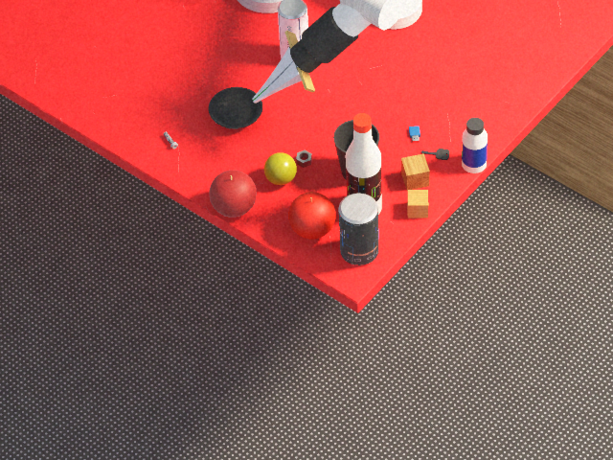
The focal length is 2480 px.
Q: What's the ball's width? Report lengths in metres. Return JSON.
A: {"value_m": 0.05}
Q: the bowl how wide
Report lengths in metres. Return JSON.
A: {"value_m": 0.1}
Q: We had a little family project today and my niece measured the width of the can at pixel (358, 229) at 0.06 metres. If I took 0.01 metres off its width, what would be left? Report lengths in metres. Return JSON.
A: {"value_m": 0.05}
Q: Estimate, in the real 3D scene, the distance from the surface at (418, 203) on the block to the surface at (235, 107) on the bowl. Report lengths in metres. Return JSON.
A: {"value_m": 0.38}
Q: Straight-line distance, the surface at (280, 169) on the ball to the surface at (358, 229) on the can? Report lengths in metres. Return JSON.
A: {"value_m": 0.21}
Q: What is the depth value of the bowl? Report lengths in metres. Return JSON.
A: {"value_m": 4.15}
